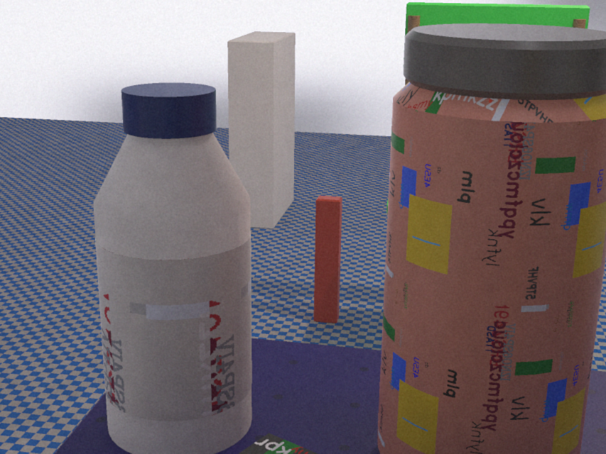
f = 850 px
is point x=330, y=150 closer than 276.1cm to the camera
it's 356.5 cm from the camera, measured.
No
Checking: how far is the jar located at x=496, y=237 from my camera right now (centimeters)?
18.8
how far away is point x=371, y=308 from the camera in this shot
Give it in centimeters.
198.6
